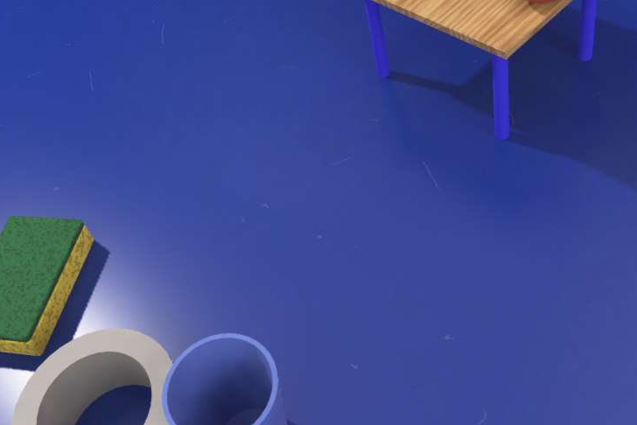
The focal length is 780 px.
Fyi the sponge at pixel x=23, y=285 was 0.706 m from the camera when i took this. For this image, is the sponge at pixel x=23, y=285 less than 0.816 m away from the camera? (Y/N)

Y

